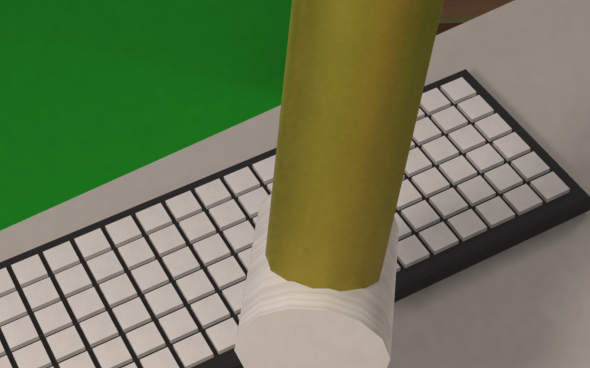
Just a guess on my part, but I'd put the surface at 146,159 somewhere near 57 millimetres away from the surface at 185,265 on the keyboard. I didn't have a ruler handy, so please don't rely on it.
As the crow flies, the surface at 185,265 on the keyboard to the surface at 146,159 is 1163 millimetres.
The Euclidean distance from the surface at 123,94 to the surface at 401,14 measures 1585 millimetres.
